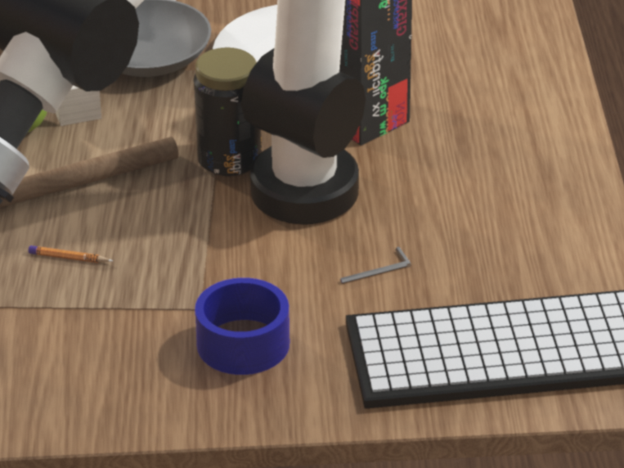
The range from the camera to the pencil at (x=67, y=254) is 2.4 meters.
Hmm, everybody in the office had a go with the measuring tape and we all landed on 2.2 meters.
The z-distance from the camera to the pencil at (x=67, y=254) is 2.2 meters.
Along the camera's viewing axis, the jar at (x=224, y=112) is 2.3 meters out.
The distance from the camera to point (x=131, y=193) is 2.3 meters.
